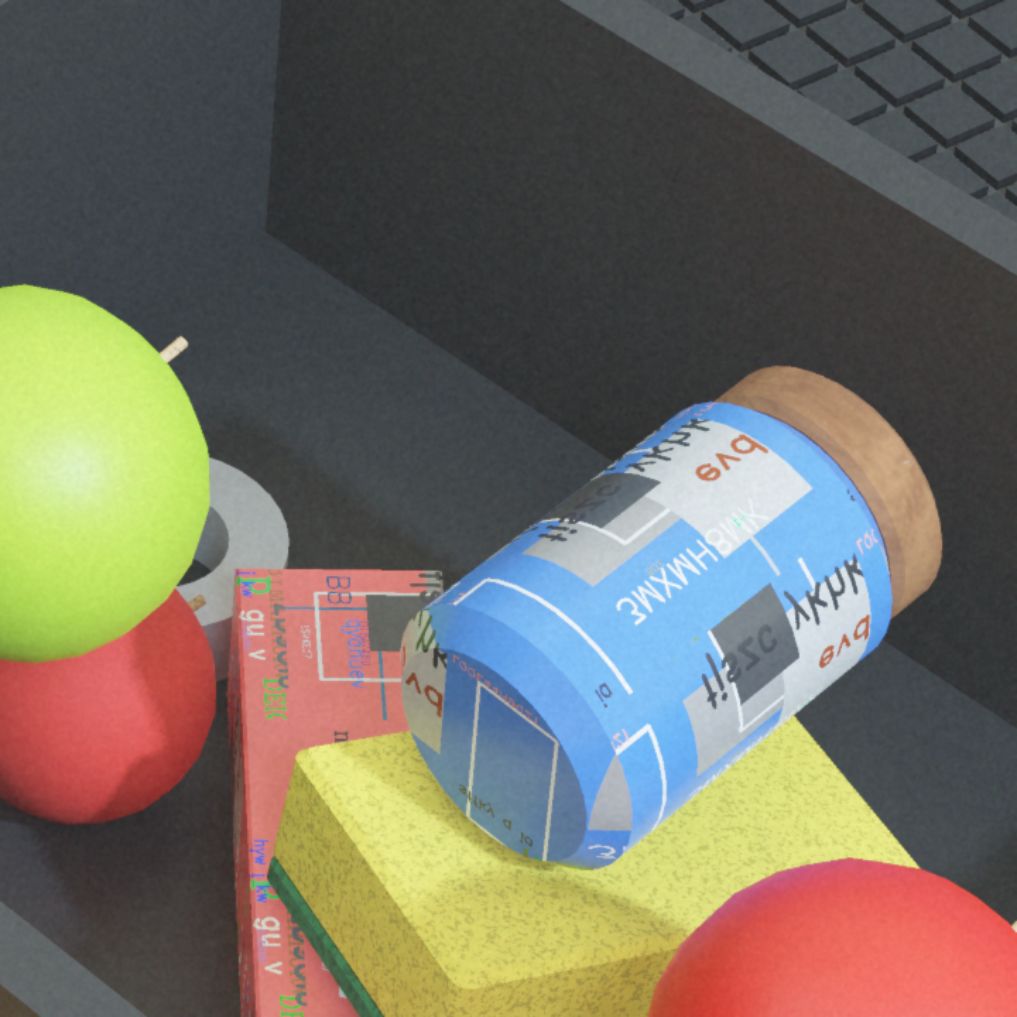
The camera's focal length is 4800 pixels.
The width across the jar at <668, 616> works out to 5.9 centimeters.
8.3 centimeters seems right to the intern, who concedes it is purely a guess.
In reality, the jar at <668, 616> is 5.9 centimeters wide.
